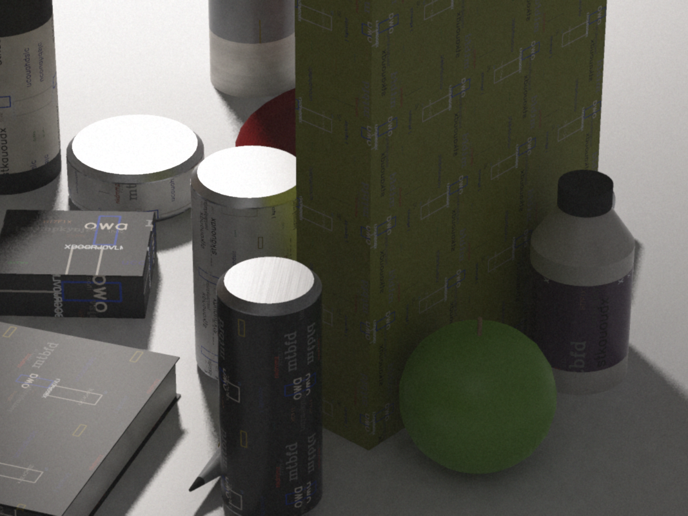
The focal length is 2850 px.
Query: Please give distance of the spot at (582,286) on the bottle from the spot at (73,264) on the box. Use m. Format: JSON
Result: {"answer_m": 0.3}
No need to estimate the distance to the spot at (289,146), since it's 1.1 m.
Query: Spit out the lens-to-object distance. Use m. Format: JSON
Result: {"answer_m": 1.1}
